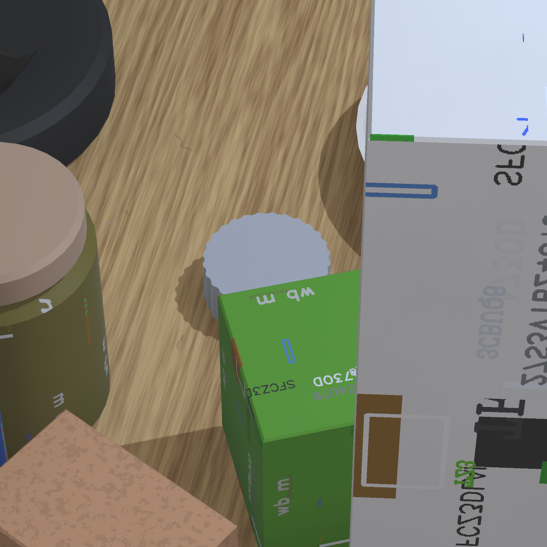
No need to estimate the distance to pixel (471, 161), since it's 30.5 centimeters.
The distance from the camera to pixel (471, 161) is 30.5 centimeters.
